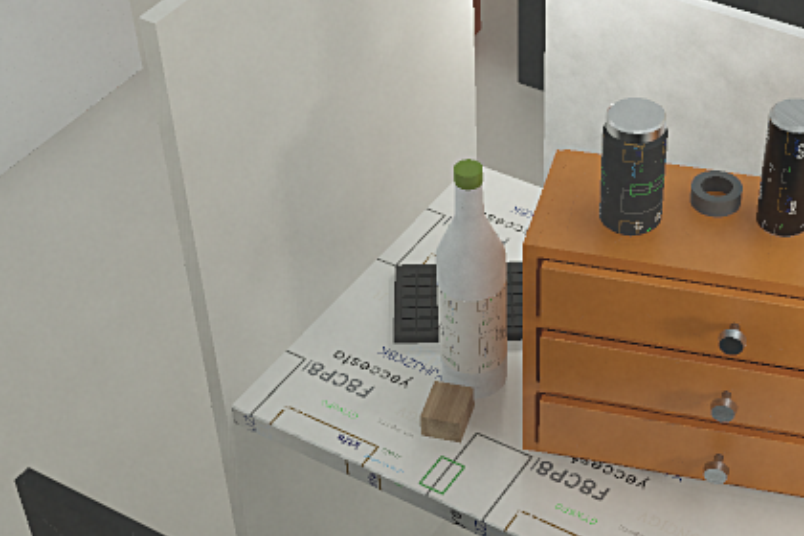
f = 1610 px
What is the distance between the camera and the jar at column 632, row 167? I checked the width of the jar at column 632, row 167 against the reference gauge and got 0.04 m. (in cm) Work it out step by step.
Actual size = 4.0 cm, as given
Opposite edges: (602, 164), (665, 168)
Size in the image = √((665 - 602)² + (168 - 164)²) = 63 px
Distance = focal length · actual size / size in the image = 1610 · 4.0 / 63 = 102.2 cm
